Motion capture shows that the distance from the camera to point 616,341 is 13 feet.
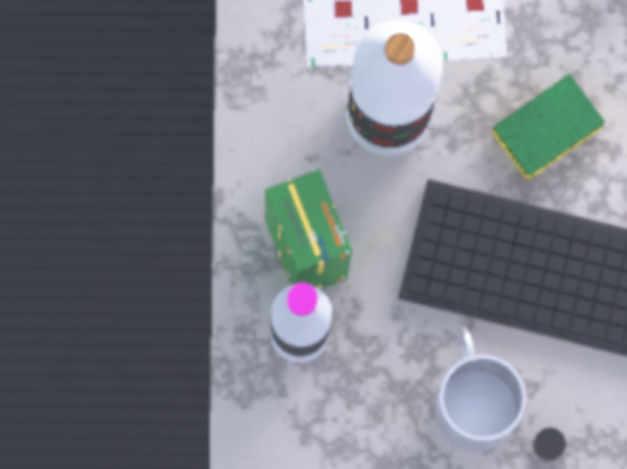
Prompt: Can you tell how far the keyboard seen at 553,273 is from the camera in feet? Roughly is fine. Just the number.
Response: 13

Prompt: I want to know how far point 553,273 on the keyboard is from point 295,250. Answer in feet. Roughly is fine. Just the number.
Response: 1

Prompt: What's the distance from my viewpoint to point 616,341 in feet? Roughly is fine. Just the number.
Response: 13

